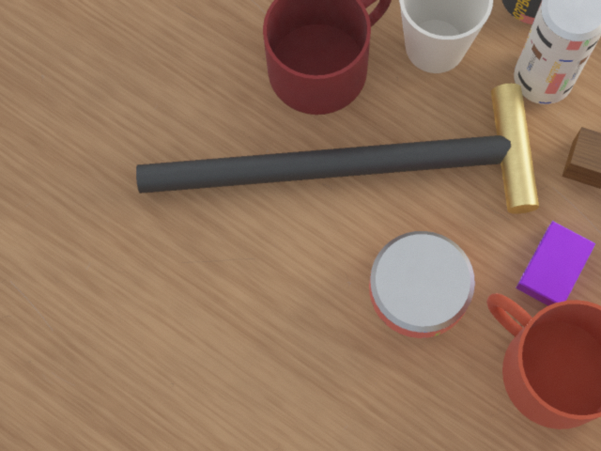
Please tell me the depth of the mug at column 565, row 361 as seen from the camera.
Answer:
The depth of the mug at column 565, row 361 is 87.6 centimeters.
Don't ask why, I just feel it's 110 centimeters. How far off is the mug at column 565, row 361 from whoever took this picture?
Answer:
The camera sees the mug at column 565, row 361 at a depth of 87.6 centimeters.
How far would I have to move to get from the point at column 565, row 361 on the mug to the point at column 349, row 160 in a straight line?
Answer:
The point at column 565, row 361 on the mug and the point at column 349, row 160 are 24.5 centimeters apart.
